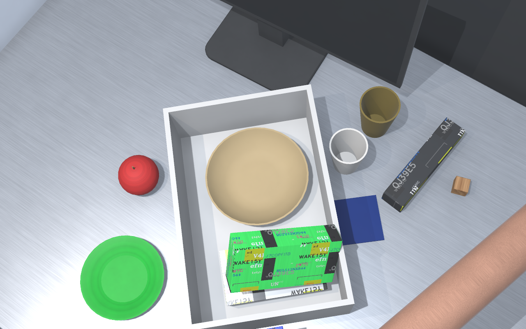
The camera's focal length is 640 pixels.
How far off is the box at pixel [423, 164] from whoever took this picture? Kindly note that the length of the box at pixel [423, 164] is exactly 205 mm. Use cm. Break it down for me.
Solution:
True size = 20.5 cm, as given
Edge pixels: (390, 204), (455, 124)
Size in pixels = √((455 - 390)² + (204 - 124)²) = 103 px
Distance = focal length · true size / size in pixels = 640 · 20.5 / 103 = 127.4 cm
